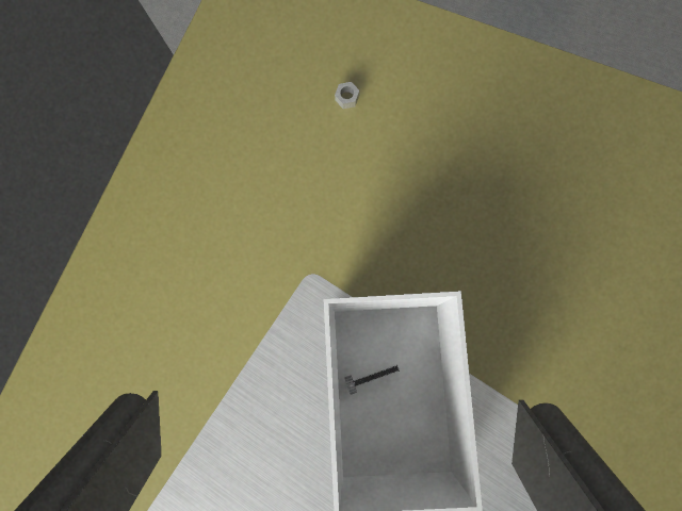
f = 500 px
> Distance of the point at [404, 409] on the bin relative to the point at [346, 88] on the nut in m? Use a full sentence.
Taking depth into account, the point at [346, 88] on the nut and the point at [404, 409] on the bin are 0.28 metres apart.
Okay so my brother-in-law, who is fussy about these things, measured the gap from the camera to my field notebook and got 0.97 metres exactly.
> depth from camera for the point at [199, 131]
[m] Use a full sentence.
The point at [199, 131] has a depth from the camera of 0.452 metres.
